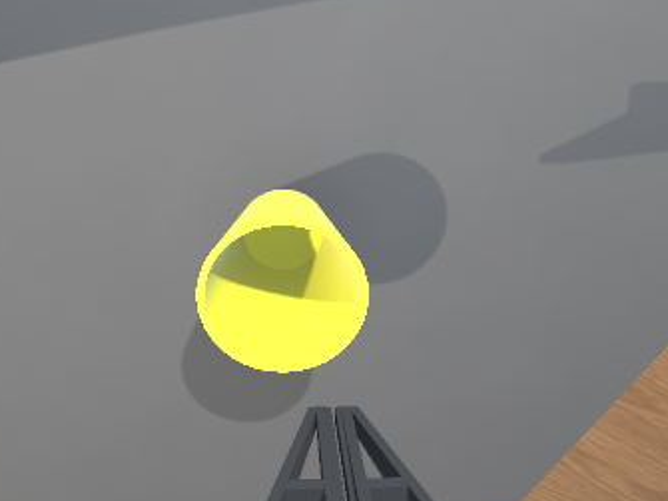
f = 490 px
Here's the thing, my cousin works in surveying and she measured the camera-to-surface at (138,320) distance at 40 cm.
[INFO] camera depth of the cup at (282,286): 37 cm
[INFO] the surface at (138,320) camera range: 40 cm
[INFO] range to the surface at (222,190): 36 cm
